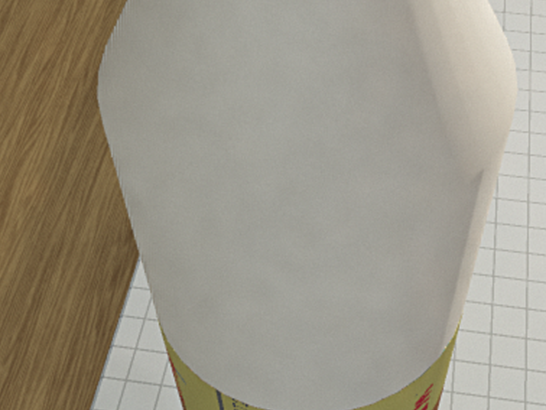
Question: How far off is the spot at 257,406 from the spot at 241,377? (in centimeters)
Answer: Around 1.4 cm, point to point.

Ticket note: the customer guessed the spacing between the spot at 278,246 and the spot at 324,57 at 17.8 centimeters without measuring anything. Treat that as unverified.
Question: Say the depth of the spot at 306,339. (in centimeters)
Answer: It's 19.5 cm away.

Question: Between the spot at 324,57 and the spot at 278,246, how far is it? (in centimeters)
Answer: The distance is about 3.7 cm.

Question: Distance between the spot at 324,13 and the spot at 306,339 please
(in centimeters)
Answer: It's about 7.7 cm.

